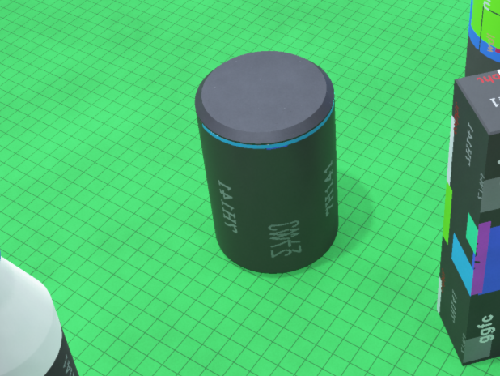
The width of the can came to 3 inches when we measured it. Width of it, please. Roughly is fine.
3 inches.
